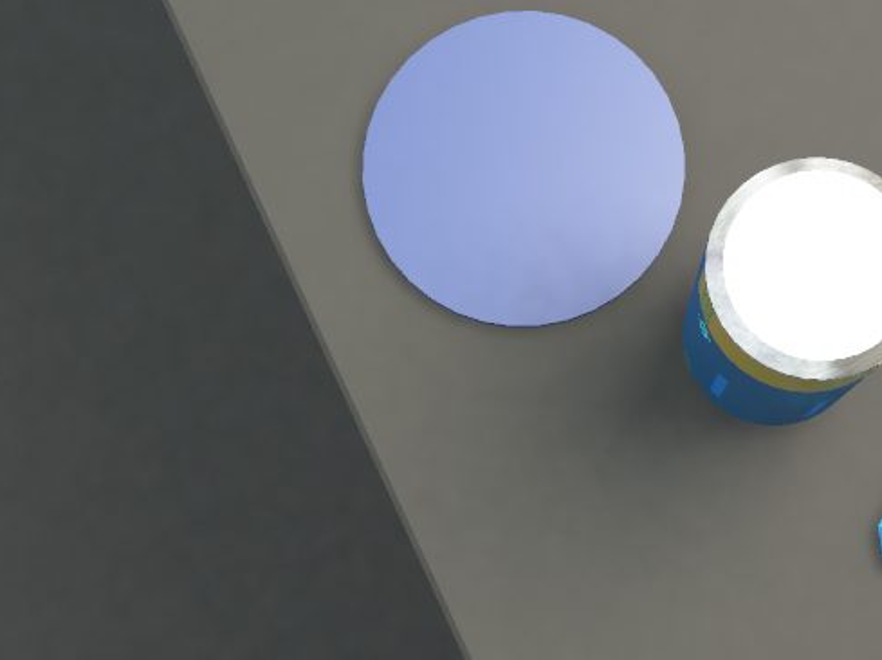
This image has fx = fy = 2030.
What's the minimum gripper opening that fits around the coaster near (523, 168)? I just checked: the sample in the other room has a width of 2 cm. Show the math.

Distance ≈ 61.5 cm
Endpoints: (363, 169), (684, 169)
Span in pixels = 684 - 363 = 321 px
Physical span = distance × span in pixels / focal length = 61.5 × 321 / 2030 = 9.7 cm
